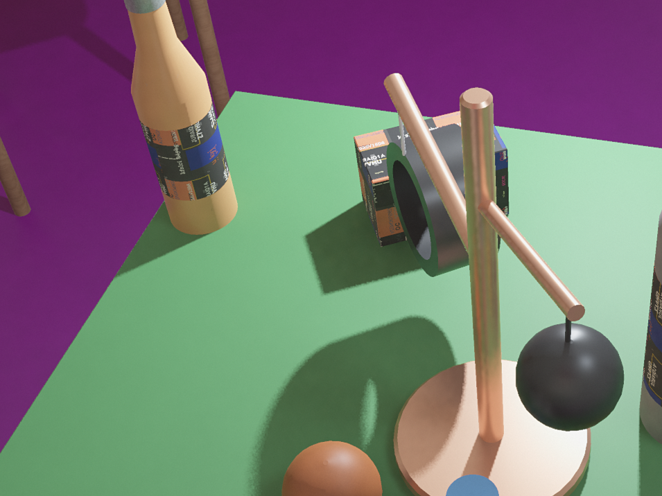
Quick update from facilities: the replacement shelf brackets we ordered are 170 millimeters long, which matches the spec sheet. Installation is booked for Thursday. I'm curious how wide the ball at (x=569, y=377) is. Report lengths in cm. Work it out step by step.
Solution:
Depth: about 60.5 cm
Opposite edges: (531, 338), (608, 415)
Apparent span = sqrt((608 - 531)^2 + (415 - 338)^2) = 109 px
Focal length: about 1180 px
True span = depth * apparent span / focal length = 60.5 * 109 / 1180 = 5.6 cm
